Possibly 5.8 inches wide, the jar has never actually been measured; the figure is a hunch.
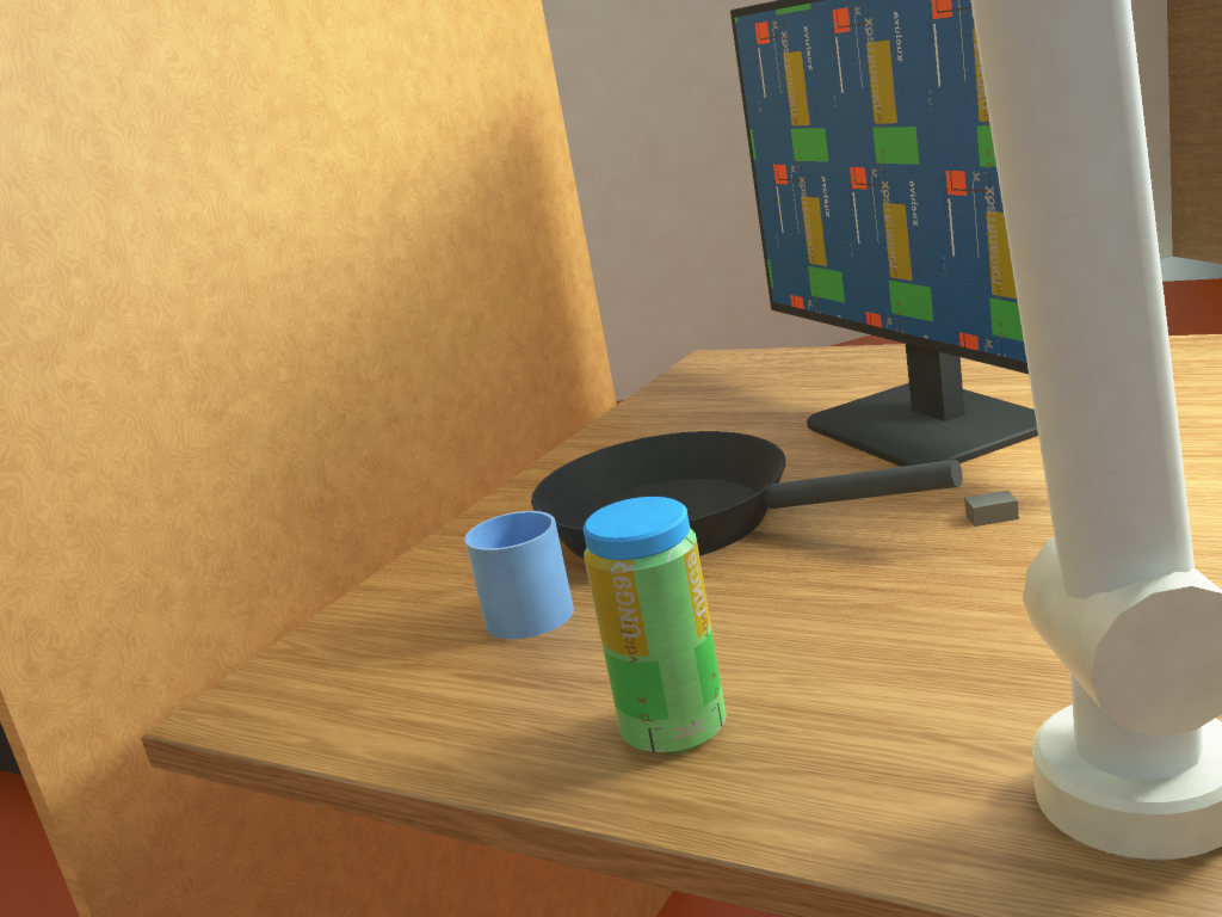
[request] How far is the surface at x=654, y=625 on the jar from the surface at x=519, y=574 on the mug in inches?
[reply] 9 inches
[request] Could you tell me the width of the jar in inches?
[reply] 2.7 inches
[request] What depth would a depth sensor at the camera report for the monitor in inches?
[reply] 46.1 inches
